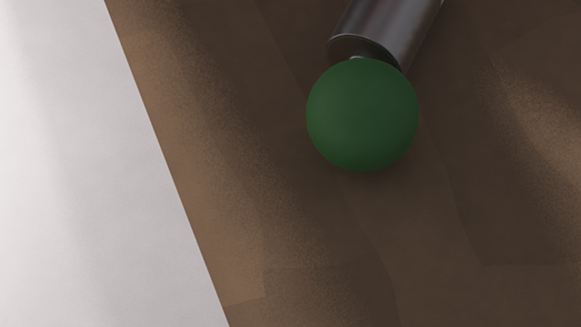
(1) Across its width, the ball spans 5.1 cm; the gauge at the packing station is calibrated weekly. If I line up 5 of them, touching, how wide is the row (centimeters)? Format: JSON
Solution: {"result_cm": 25.5}
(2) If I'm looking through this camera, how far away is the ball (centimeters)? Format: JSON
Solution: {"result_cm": 66.2}
